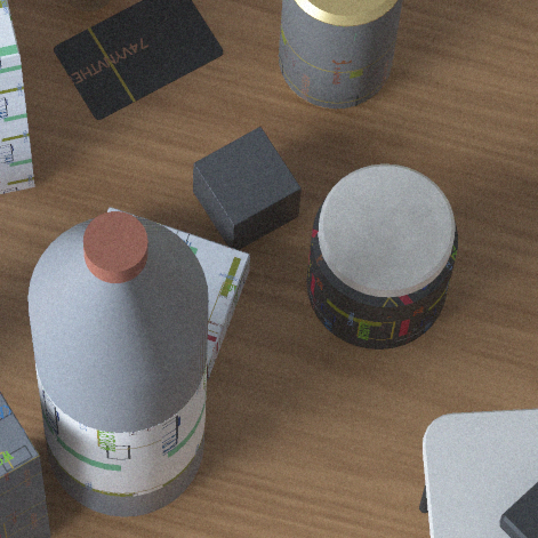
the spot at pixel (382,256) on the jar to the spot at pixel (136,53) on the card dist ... 0.23 meters
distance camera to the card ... 1.81 meters
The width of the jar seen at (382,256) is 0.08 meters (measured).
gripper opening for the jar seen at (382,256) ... 0.08 meters
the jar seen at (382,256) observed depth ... 1.7 meters
